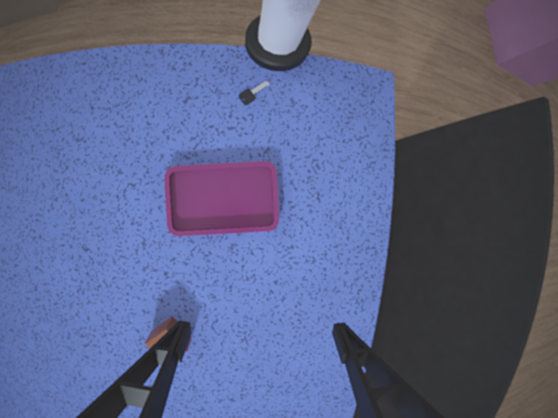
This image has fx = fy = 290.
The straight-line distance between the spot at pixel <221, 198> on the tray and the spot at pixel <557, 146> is 217.8 centimeters.
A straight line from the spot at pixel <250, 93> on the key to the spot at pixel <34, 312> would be 47.2 centimeters long.
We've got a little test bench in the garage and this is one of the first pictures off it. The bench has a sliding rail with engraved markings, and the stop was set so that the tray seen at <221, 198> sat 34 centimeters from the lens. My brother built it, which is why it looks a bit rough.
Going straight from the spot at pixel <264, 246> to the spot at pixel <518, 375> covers 226.6 centimeters.
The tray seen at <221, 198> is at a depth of 34 centimeters.
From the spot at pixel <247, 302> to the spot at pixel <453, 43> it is 145.8 centimeters.
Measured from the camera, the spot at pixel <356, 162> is 36.6 centimeters away.
